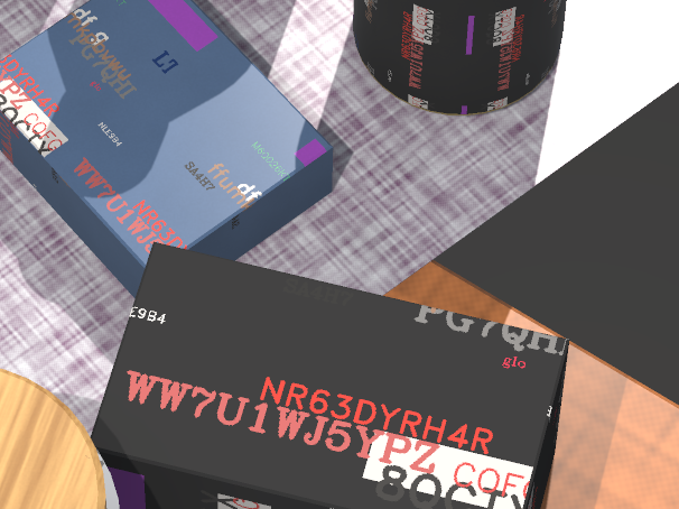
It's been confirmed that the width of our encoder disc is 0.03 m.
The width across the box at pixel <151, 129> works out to 0.09 m.
